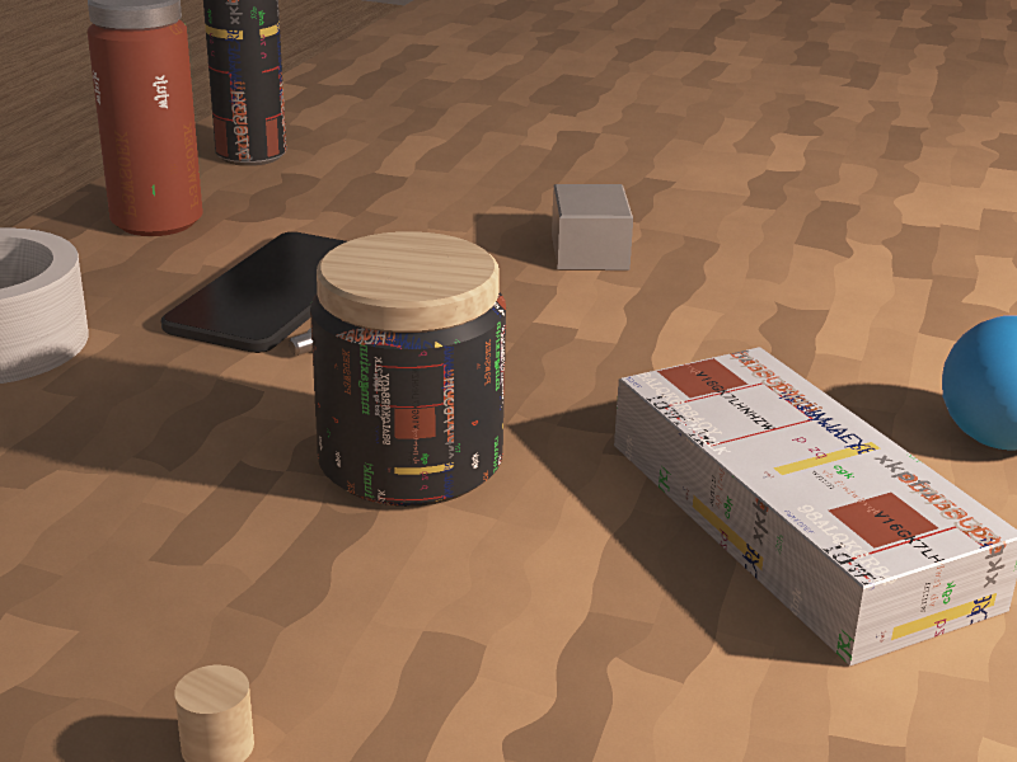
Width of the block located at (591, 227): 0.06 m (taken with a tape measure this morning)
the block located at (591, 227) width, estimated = 0.06 m.
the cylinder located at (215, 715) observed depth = 0.59 m.
